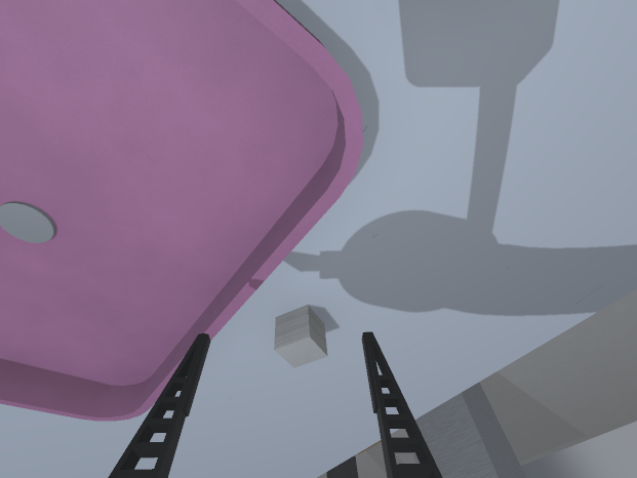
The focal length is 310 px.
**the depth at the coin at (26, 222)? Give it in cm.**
approximately 15.9cm

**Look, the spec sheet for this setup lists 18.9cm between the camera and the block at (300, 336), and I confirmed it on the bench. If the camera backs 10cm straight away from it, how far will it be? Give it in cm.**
28.9cm

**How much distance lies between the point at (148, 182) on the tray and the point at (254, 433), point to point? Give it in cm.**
approximately 29.7cm

